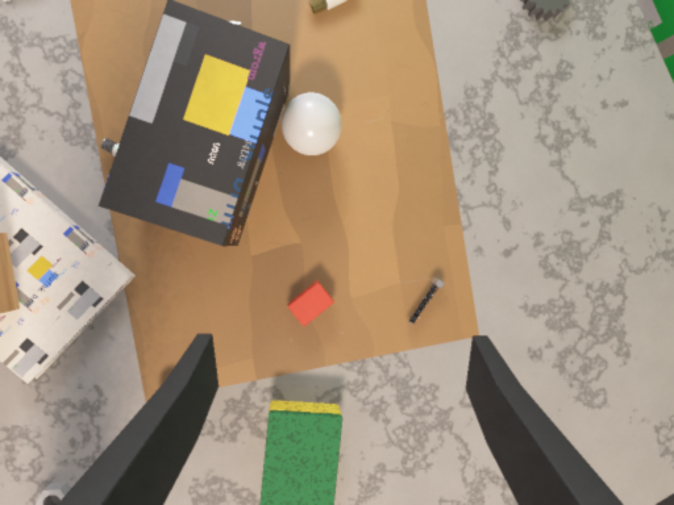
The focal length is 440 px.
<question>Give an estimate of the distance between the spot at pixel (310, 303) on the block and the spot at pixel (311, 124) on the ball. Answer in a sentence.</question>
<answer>The Euclidean distance from the spot at pixel (310, 303) on the block to the spot at pixel (311, 124) on the ball measures 167 millimetres.</answer>
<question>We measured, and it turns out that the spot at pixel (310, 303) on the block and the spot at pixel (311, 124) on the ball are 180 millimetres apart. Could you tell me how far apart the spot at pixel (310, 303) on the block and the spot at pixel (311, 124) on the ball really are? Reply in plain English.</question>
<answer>Straight-line distance, the spot at pixel (310, 303) on the block to the spot at pixel (311, 124) on the ball: 180 millimetres.</answer>
